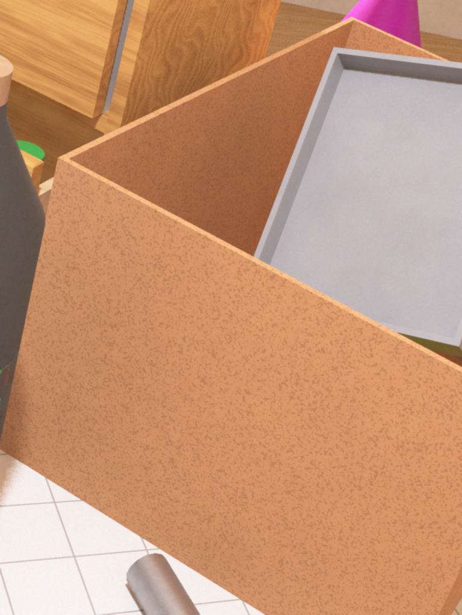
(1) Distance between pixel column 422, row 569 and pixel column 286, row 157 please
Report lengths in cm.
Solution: 44
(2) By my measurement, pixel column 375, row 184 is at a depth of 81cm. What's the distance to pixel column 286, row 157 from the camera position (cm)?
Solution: 107.9
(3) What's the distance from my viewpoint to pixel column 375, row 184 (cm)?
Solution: 81
